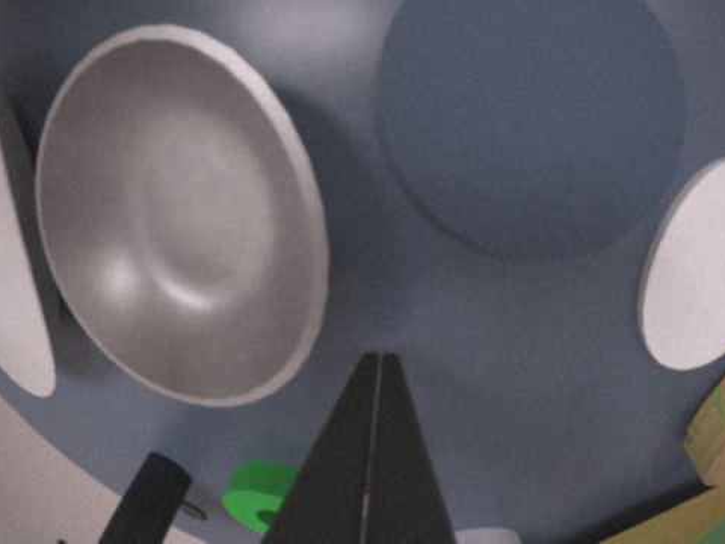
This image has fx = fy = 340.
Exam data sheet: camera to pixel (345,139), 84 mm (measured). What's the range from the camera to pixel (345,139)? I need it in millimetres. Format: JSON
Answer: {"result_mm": 84}
